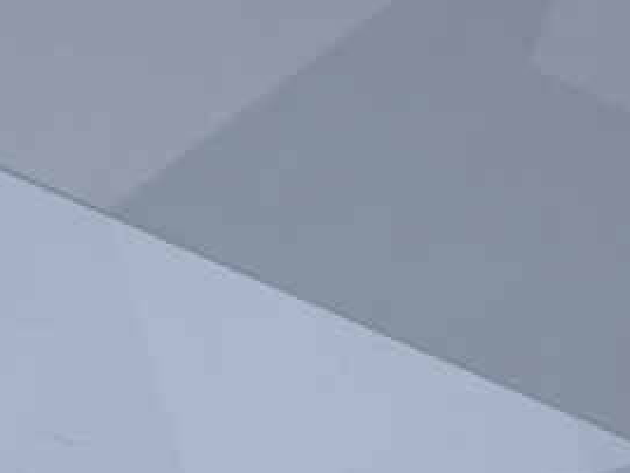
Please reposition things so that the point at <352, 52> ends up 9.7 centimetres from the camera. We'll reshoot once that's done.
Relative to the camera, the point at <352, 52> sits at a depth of 108.9 centimetres.
